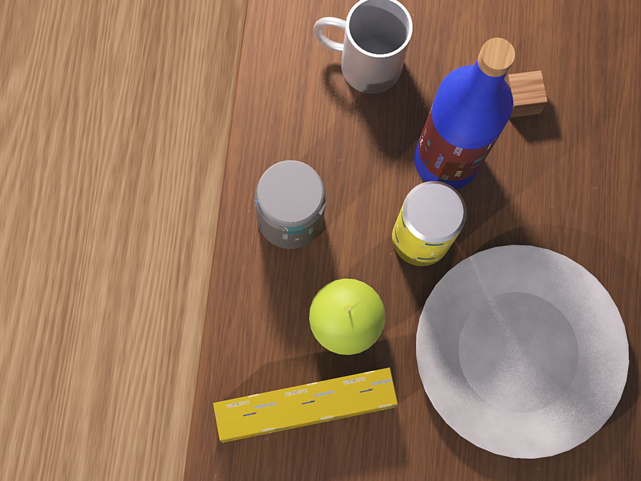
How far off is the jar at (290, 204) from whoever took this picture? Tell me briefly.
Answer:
The depth of the jar at (290, 204) is 42.2 inches.
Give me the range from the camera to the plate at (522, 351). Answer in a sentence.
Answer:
Along the camera's viewing axis, the plate at (522, 351) is 45.2 inches out.
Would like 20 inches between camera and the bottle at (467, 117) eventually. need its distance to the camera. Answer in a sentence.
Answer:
Seen from the camera, the bottle at (467, 117) lies at a depth of 39.2 inches.
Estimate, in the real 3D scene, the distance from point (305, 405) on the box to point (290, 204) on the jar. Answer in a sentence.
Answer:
As the crow flies, point (305, 405) on the box to point (290, 204) on the jar is 8.3 inches.
